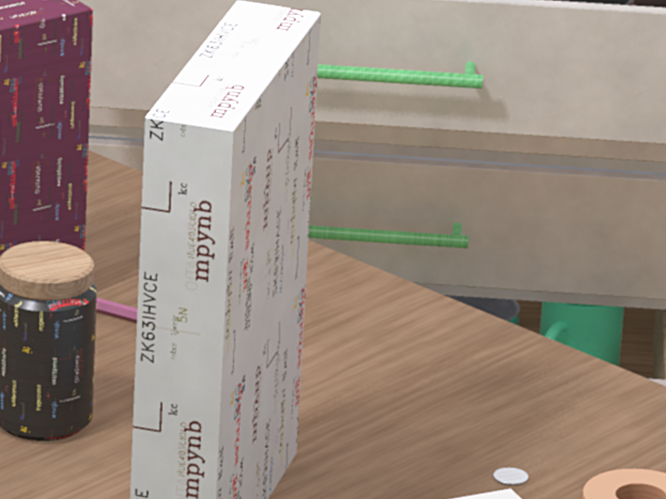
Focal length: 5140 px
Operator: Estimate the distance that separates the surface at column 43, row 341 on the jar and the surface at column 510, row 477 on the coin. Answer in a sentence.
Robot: The 3D distance between the surface at column 43, row 341 on the jar and the surface at column 510, row 477 on the coin comes to 1 ft.
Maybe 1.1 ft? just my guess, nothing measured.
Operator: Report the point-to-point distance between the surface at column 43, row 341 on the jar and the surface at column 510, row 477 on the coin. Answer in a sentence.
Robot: The straight-line distance between the surface at column 43, row 341 on the jar and the surface at column 510, row 477 on the coin is 1 ft.
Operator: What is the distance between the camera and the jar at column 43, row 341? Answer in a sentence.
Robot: The distance between the lens and the jar at column 43, row 341 is 10.5 ft.
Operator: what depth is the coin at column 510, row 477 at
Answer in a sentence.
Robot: The depth at the coin at column 510, row 477 is 10.5 ft.
